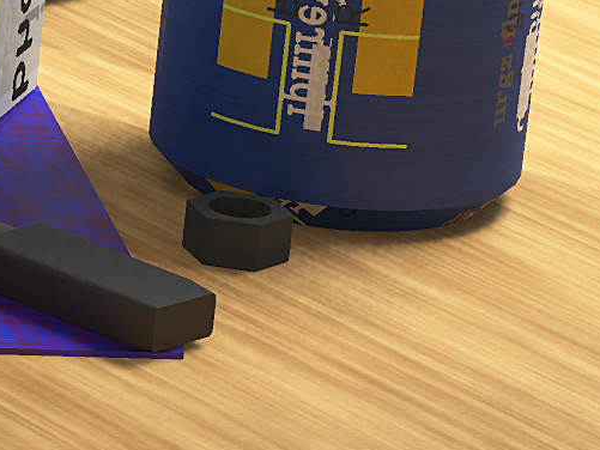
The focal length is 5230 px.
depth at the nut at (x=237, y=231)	882 millimetres
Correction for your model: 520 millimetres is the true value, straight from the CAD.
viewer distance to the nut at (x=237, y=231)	520 millimetres
